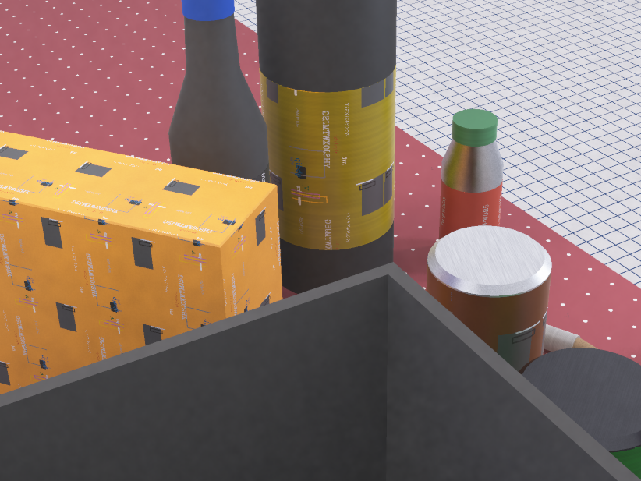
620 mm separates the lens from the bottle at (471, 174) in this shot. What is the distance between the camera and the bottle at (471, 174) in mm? 620 mm
